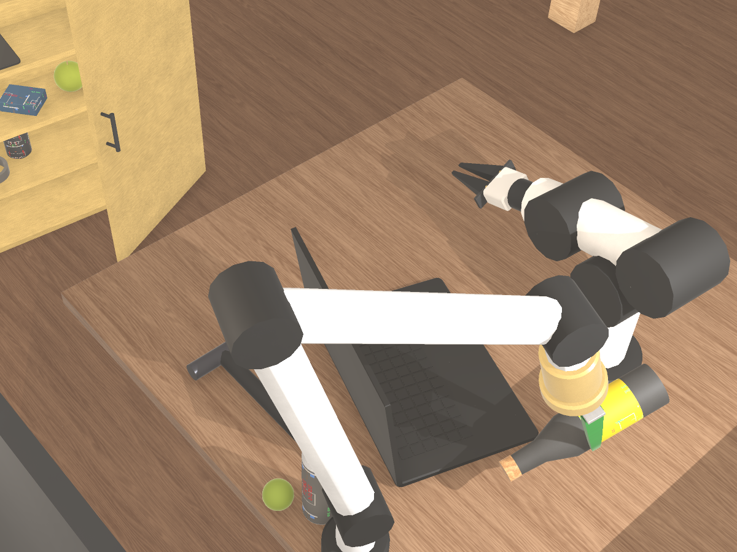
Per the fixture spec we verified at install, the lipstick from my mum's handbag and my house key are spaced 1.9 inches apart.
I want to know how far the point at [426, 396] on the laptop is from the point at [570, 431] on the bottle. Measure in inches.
My estimate is 10.3 inches.
